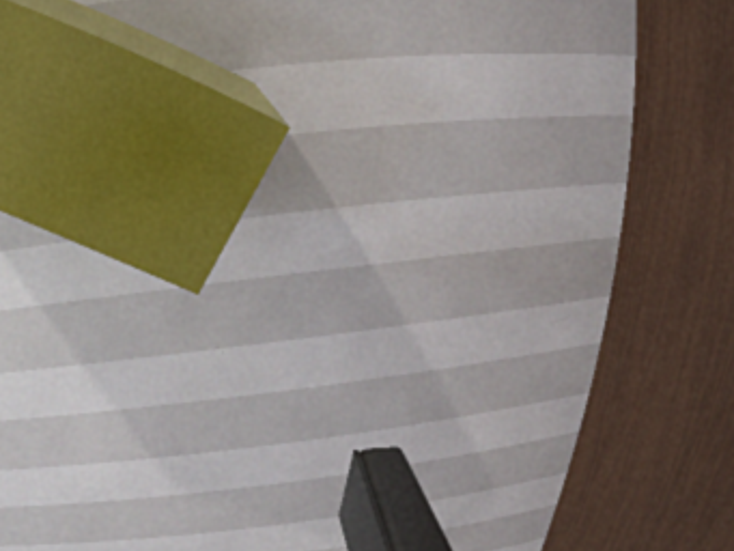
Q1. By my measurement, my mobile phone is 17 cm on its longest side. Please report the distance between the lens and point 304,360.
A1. 24.6 cm

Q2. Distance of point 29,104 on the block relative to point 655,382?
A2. 23.9 cm

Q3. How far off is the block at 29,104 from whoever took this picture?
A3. 11.9 cm

